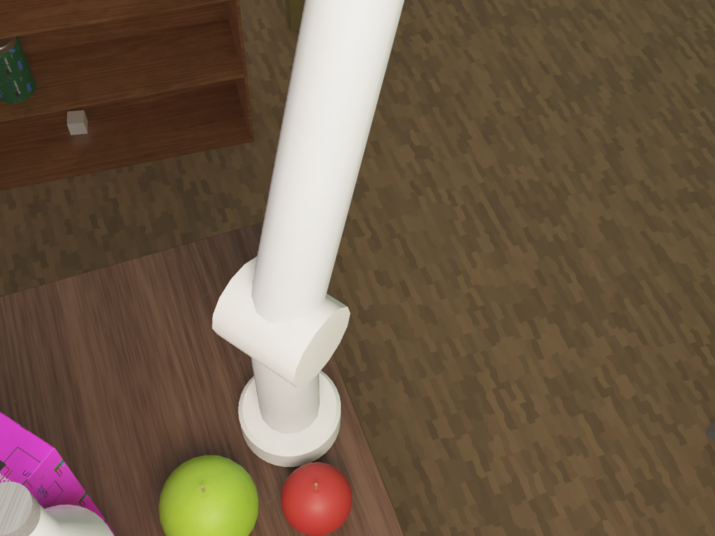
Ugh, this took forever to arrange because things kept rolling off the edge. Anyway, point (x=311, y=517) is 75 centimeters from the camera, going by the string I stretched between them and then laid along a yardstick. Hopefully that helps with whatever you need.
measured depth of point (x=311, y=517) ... 75 centimeters
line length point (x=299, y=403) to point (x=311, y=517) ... 9.3 centimeters
